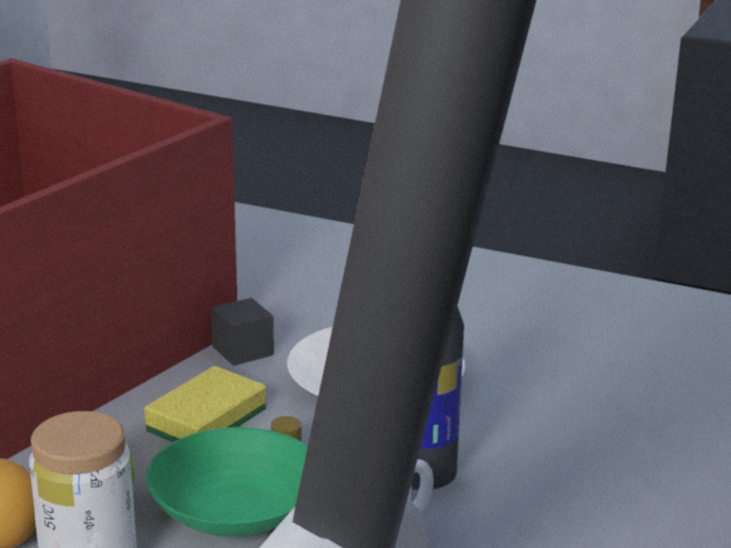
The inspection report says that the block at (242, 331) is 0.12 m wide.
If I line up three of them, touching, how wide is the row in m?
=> That would be 0.36 m.
